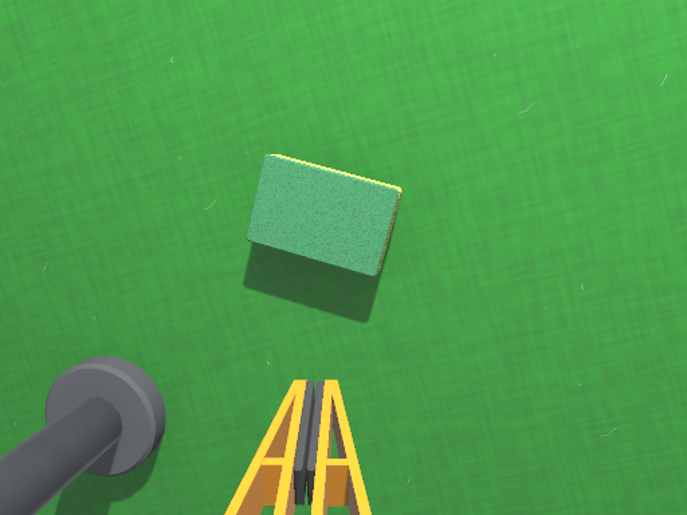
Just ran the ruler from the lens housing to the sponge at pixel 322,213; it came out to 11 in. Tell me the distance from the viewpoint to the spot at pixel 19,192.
12.8 in
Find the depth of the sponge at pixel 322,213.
11 in
